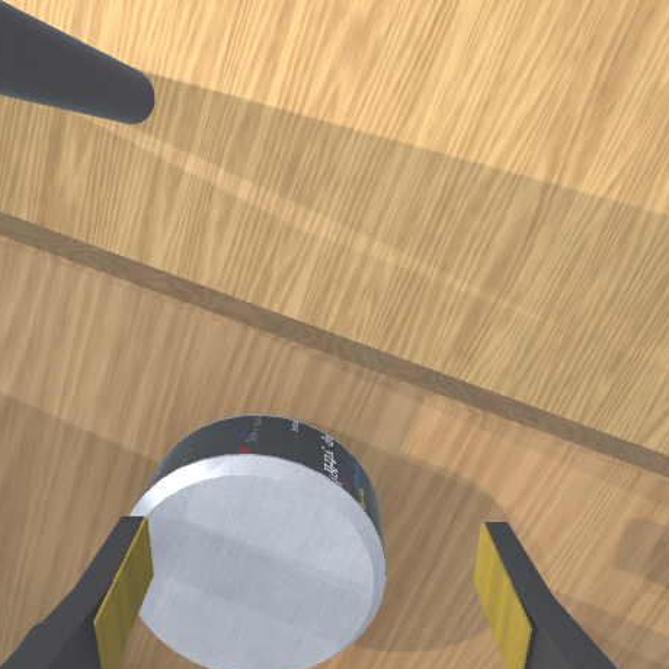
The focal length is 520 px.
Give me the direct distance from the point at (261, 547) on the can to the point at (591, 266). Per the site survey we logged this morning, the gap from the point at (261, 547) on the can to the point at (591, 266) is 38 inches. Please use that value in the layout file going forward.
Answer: 38 inches
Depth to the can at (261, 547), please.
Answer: ~6.1 inches
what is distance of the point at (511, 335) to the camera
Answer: ~39.6 inches
